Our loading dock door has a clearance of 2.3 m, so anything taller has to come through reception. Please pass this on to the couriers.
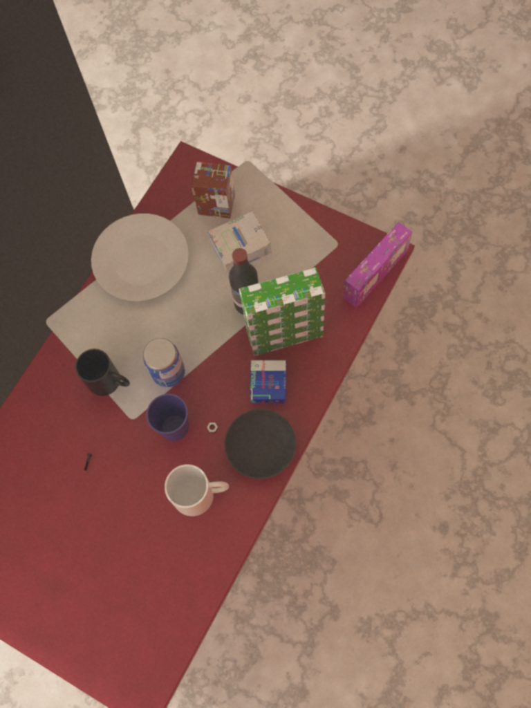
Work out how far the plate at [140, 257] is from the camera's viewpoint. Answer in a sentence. It's roughly 1.9 m from the lens.
